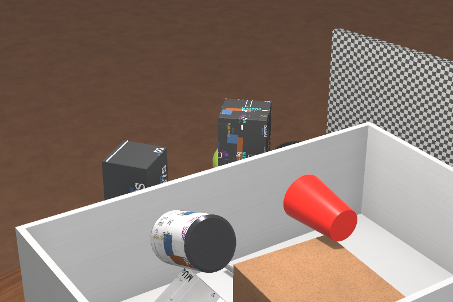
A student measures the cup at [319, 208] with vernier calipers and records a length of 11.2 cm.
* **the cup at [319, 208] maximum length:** 11.2 cm
